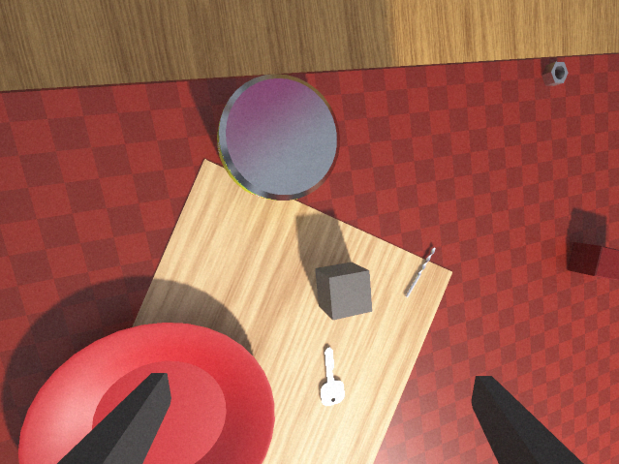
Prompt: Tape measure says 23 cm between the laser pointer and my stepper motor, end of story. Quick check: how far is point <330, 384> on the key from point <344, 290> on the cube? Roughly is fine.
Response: about 10 cm

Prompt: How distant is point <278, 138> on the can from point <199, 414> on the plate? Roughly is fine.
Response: about 22 cm

